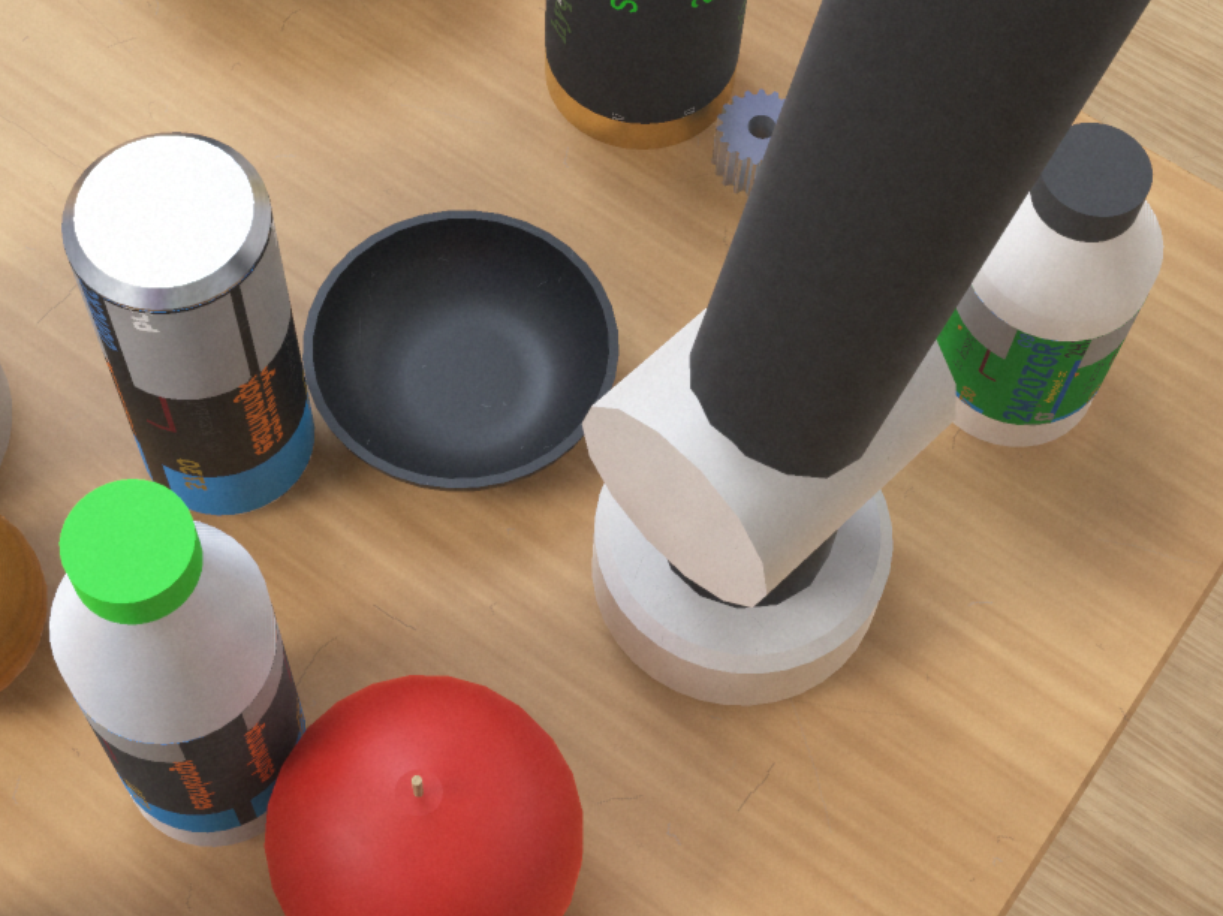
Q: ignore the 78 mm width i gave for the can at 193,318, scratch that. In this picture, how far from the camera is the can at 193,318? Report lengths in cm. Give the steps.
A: Actual span ≈ 5.1 cm
Edge pixels: (105, 357), (286, 291)
Apparent span = √((286 − 105)² + (357 − 291)²) = 193 px
Focal length ≈ 2130 px
Distance = focal length × actual span ÷ apparent span = 2130 × 5.1 ÷ 193 = 56.3 cm
